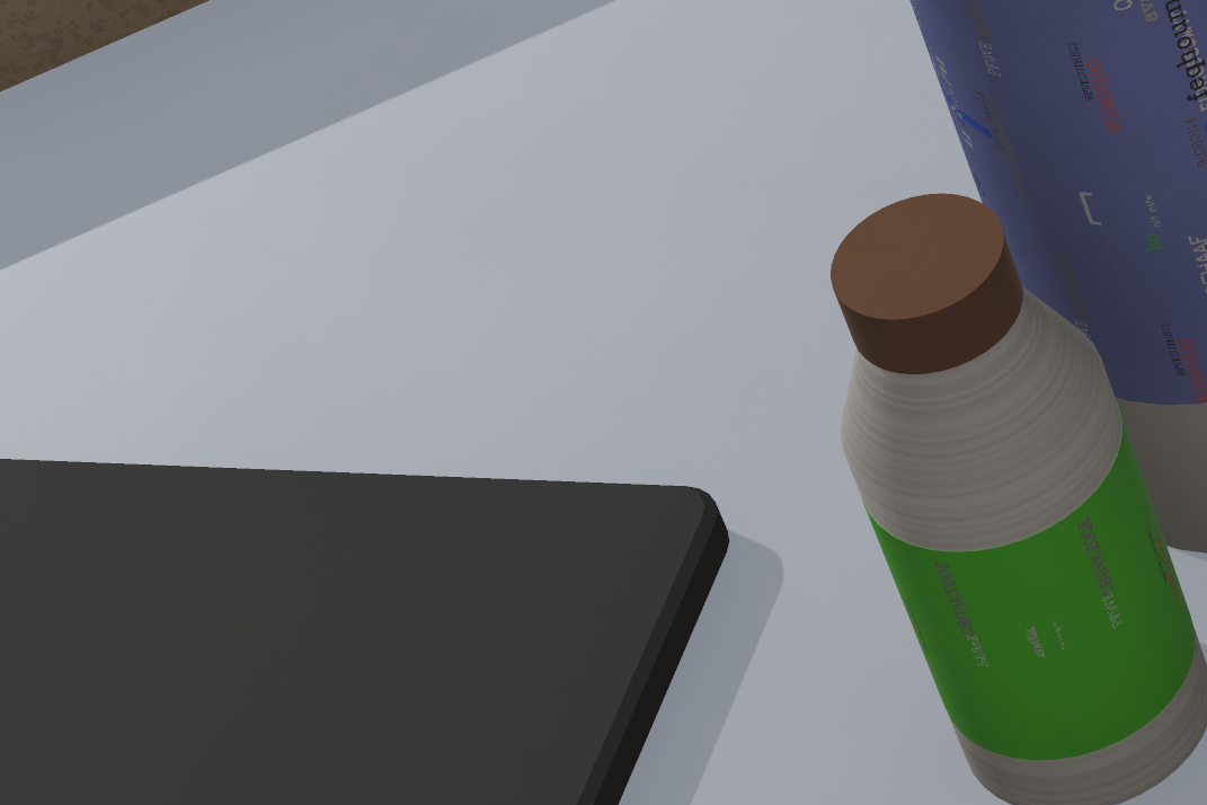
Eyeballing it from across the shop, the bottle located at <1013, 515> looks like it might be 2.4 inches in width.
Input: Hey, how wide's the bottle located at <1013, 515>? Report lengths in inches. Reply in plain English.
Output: 1.8 inches, roughly.
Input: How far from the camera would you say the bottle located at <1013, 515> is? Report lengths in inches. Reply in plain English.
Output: Around 34.3 inches.
